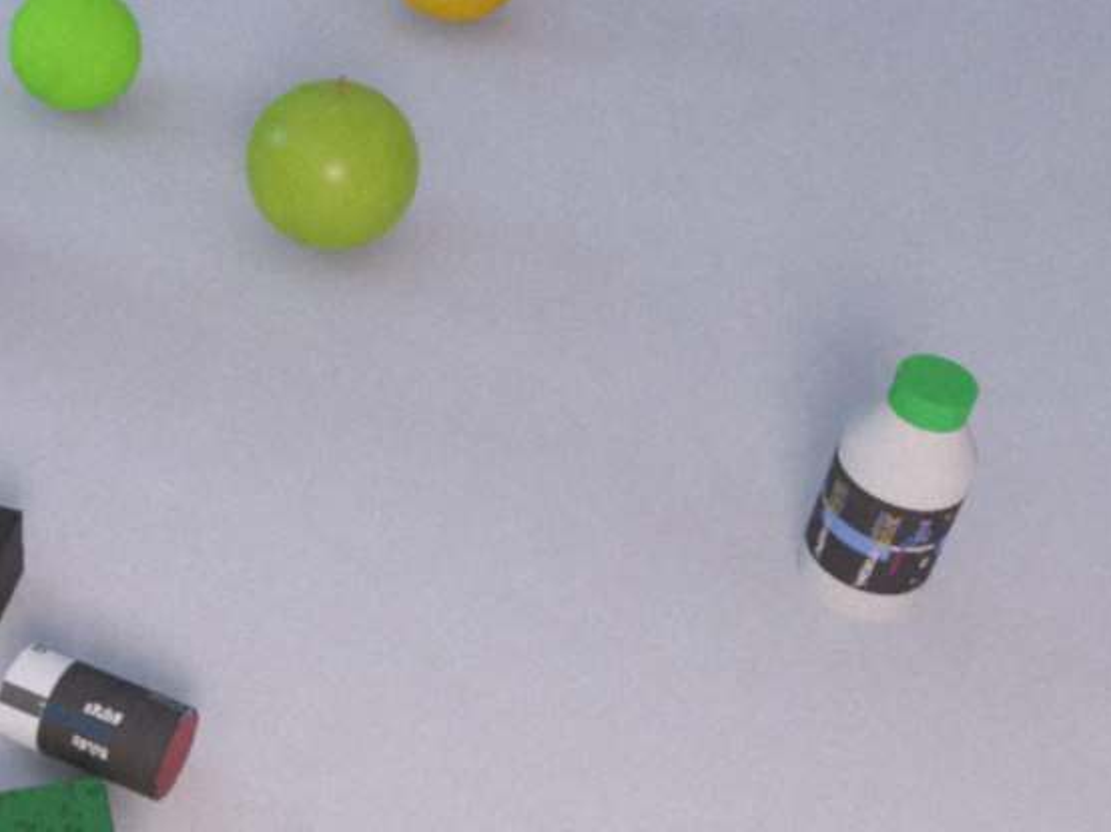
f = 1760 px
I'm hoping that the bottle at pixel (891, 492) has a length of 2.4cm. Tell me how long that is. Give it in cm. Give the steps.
Depth ≈ 67.4 cm
Edges: (844, 614), (946, 359)
Apparent span = √((946 - 844)² + (614 - 359)²) = 275 px
Actual span = depth × apparent span / focal length = 67.4 × 275 / 1760 = 10.5 cm
